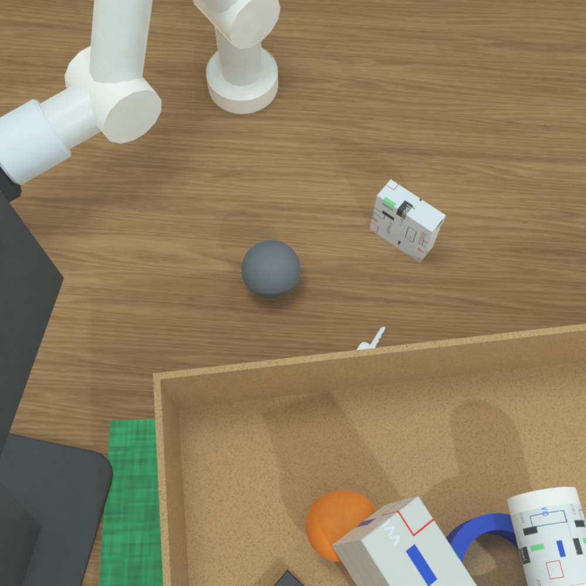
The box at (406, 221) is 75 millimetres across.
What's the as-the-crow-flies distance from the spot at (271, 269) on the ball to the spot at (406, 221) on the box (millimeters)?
151

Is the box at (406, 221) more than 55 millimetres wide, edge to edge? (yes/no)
yes

